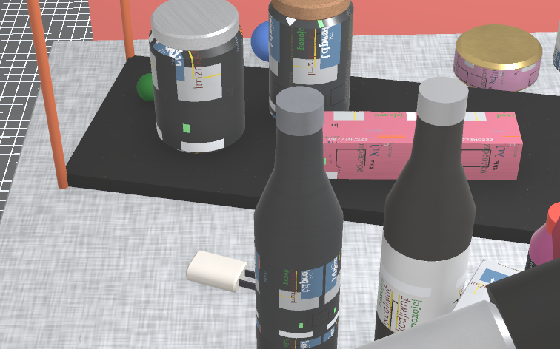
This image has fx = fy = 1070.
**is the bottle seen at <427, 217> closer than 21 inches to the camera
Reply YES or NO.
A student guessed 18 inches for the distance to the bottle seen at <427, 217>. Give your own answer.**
NO.

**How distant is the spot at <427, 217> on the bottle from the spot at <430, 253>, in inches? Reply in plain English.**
The distance is about 1.1 inches.

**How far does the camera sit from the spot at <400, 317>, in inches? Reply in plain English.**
Approximately 29.7 inches.

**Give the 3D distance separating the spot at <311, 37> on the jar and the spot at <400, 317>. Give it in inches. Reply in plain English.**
Looks like 11.6 inches.

